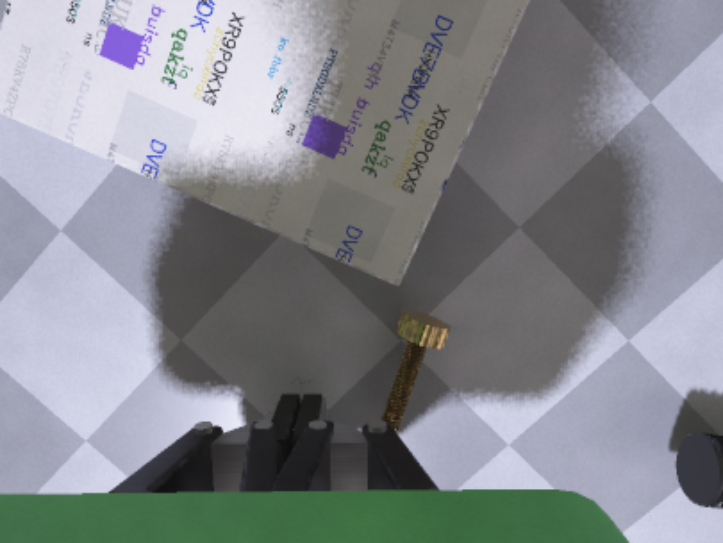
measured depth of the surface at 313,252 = 15 cm
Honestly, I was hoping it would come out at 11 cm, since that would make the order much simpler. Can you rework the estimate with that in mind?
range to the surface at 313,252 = 15 cm
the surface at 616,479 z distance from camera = 16 cm
